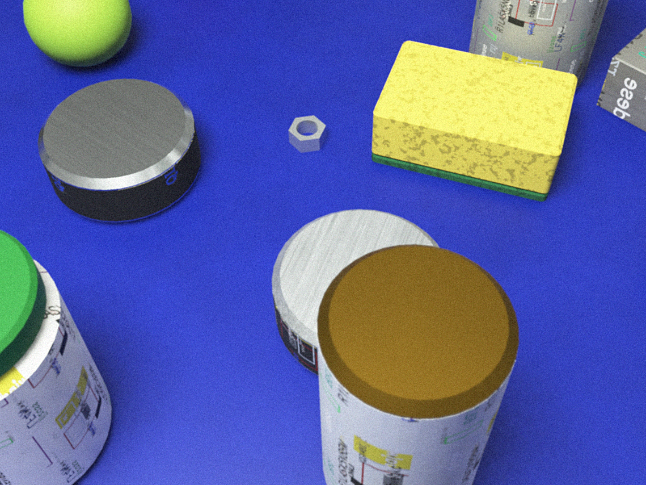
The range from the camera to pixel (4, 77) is 20.4 inches.
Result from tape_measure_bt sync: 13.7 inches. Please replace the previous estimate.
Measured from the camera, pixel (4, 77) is 13.7 inches away.
